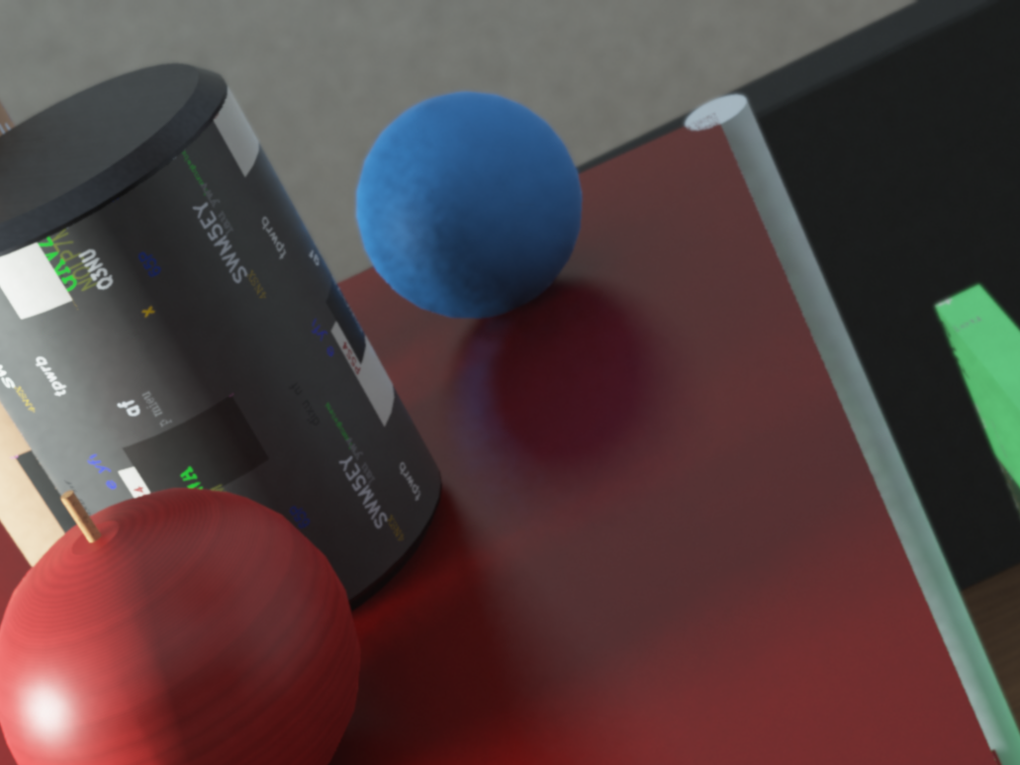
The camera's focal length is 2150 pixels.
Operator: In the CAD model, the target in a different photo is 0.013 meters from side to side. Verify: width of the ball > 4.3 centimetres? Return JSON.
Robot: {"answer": true}
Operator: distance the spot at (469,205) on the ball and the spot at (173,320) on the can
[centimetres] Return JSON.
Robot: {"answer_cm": 11.3}
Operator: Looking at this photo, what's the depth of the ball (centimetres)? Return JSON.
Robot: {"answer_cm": 51.3}
